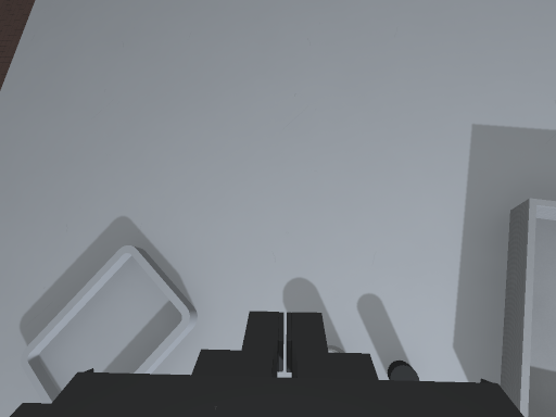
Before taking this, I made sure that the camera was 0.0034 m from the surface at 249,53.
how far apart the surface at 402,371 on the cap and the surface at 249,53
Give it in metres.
0.296 m

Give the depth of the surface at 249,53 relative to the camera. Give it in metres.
I think there's been a mix-up: it looks like 0.34 m, not 0.0034 m.

